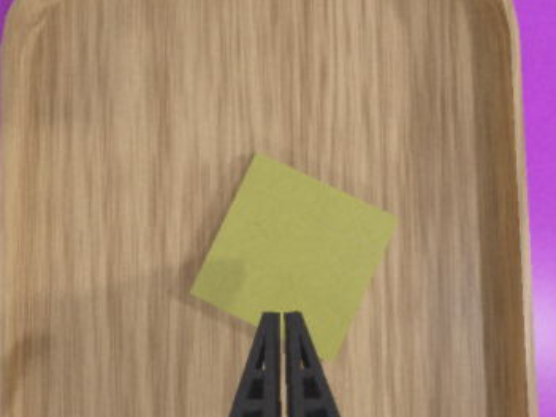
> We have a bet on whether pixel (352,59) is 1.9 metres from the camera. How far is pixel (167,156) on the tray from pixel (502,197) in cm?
about 11.1 cm
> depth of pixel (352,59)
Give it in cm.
about 16.6 cm
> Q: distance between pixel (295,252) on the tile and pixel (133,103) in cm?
about 7.5 cm
